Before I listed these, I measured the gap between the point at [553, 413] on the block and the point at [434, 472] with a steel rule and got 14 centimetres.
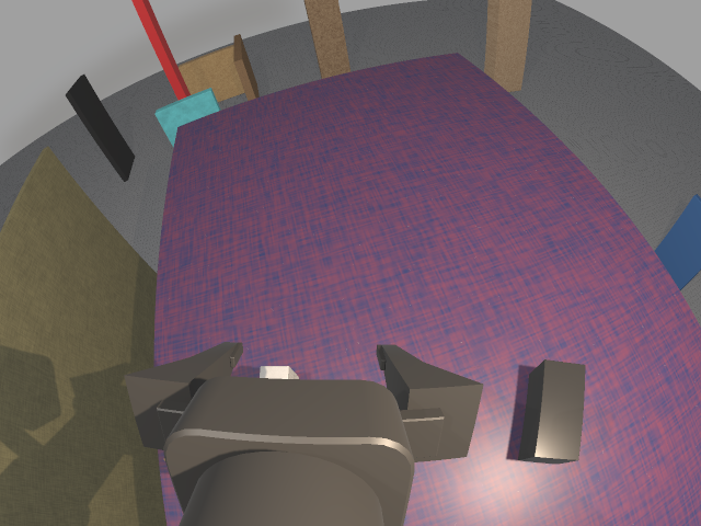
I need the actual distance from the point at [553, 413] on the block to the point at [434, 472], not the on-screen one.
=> 14 centimetres
